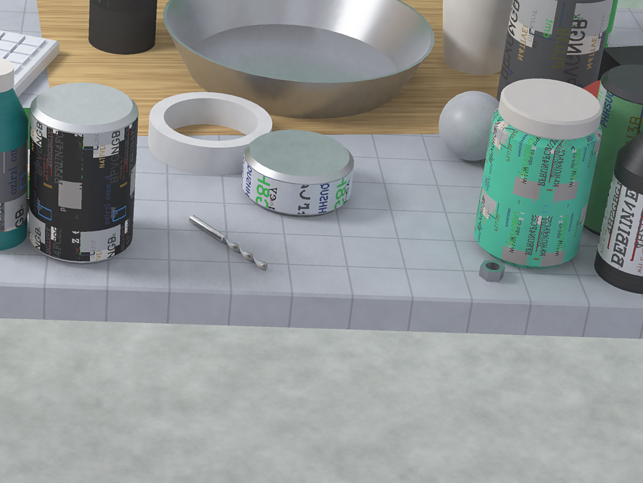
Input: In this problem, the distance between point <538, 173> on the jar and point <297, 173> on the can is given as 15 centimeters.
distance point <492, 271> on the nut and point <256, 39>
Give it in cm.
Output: 34.6 centimeters
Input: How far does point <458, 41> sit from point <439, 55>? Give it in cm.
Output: It comes to 3.7 centimeters.
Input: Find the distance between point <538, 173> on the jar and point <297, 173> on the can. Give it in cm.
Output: 15 centimeters
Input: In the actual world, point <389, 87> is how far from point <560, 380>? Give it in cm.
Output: Straight line: 110.5 centimeters.
